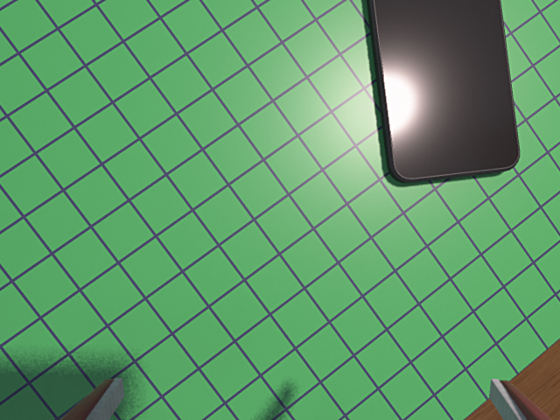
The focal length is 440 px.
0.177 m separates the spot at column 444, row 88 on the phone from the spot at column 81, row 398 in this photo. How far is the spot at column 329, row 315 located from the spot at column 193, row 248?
Straight line: 0.057 m.
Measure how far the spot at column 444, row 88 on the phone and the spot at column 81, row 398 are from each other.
I'll go with the given 0.177 m.
